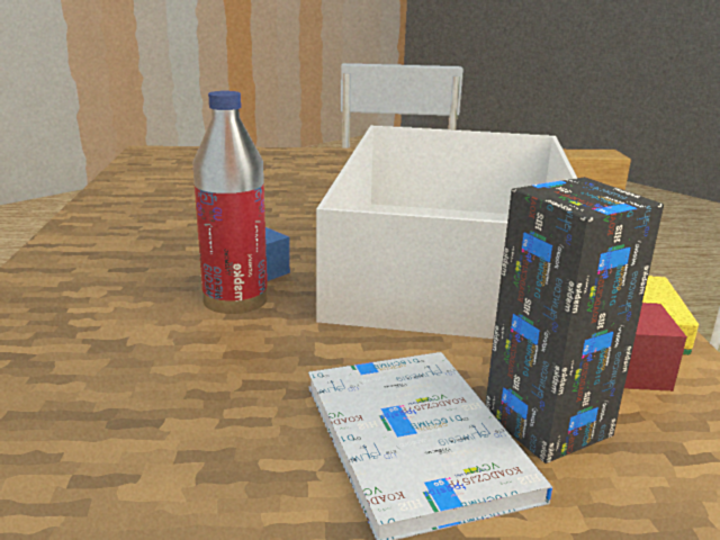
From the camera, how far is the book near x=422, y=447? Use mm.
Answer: 486
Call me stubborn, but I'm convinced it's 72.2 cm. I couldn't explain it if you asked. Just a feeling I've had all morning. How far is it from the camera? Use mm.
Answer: 486
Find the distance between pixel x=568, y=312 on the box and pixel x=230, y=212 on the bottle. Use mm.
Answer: 343
